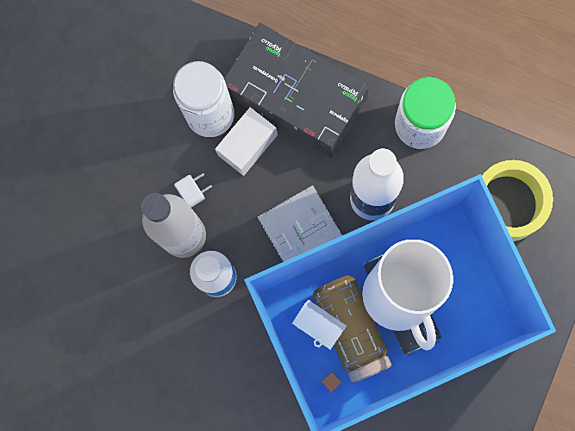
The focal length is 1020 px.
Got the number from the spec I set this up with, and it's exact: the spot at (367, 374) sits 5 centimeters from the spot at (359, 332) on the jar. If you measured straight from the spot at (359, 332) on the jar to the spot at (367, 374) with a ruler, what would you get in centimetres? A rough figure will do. I get 5 centimeters.
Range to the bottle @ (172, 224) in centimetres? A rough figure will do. The depth is 111 centimeters.
